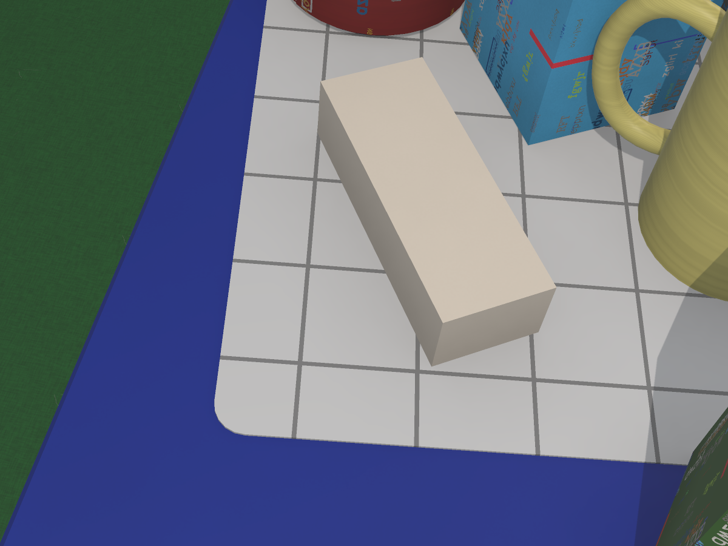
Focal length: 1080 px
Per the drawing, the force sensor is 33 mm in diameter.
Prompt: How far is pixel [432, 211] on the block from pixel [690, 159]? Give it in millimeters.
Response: 88 mm.

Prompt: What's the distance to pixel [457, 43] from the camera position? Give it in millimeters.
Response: 456 mm.

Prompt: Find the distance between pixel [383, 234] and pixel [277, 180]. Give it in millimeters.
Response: 54 mm.

